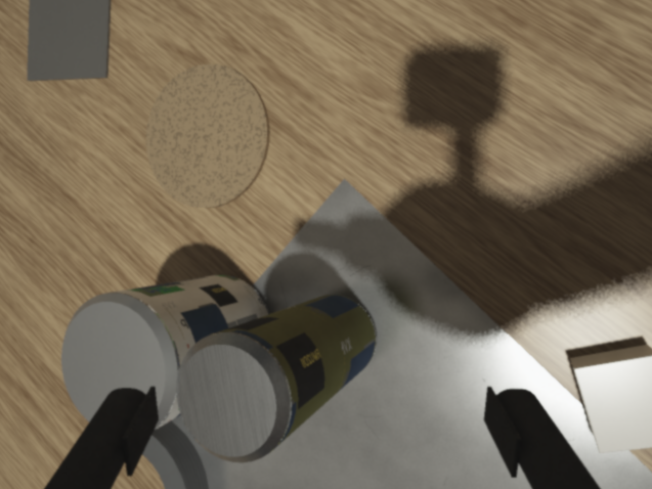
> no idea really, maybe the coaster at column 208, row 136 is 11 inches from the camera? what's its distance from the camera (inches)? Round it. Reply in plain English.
Estimated at 14 inches.
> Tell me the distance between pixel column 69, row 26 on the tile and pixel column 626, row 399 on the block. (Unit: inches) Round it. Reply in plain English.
Roughly 17 inches in a straight line.
